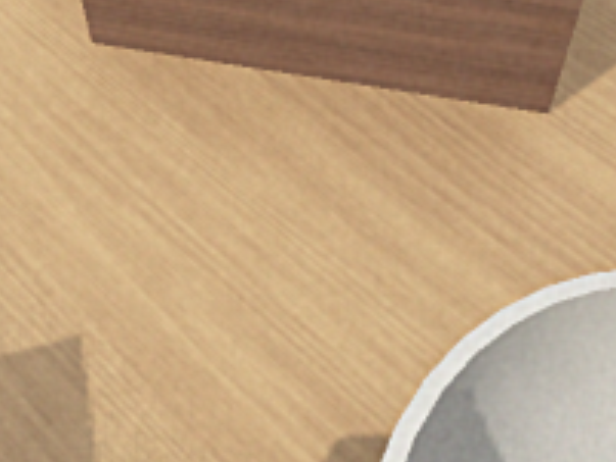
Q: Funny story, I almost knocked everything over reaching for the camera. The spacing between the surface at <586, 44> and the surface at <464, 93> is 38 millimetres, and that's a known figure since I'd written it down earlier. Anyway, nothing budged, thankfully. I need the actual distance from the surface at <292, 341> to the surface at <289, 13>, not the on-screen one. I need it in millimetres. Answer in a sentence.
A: A string stretched from the surface at <292, 341> to the surface at <289, 13> would measure 69 millimetres.
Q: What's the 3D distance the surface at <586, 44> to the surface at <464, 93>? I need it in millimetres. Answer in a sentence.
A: The segment joining the surface at <586, 44> and the surface at <464, 93> has a length of 38 millimetres.
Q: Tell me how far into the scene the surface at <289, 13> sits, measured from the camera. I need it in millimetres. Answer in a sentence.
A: The depth of the surface at <289, 13> is 203 millimetres.
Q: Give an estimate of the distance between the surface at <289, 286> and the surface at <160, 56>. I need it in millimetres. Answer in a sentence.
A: Measured point to point, the surface at <289, 286> and the surface at <160, 56> are 67 millimetres apart.
